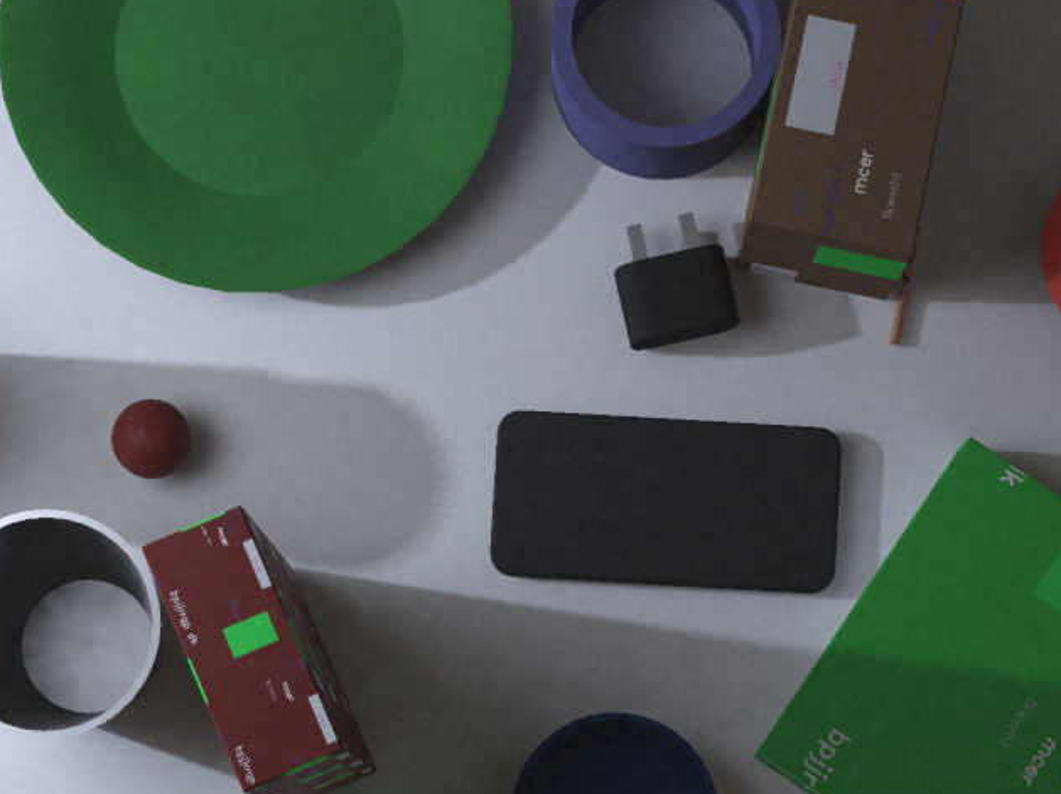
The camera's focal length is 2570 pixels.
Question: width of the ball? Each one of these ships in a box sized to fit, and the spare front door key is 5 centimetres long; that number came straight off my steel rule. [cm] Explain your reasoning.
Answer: Distance ≈ 104.2 cm
Opposite edges: (112, 439), (191, 439)
Span in pixels = 191 − 112 = 79 px
Physical span = distance × span in pixels ÷ focal length = 104.2 × 79 ÷ 2570 = 3.2 cm
